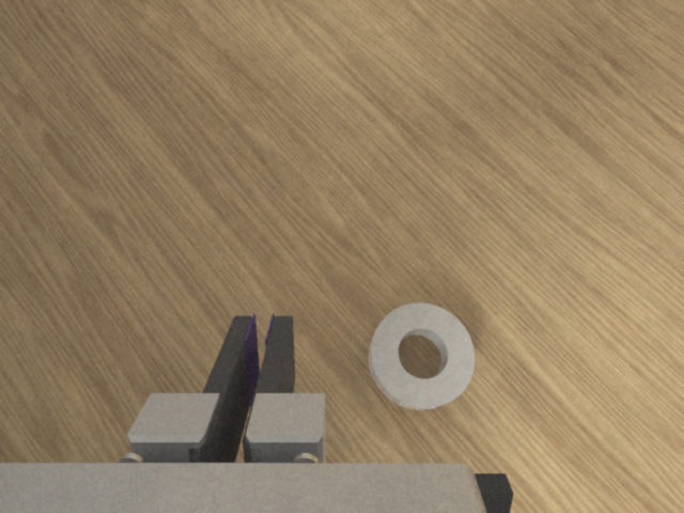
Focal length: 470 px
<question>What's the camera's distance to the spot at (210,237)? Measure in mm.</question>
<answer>343</answer>
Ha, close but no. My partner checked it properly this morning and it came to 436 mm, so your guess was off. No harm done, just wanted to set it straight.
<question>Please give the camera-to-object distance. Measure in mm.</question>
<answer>436</answer>
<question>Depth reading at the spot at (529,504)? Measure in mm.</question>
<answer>367</answer>
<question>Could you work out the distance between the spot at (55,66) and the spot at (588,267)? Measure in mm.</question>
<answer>574</answer>
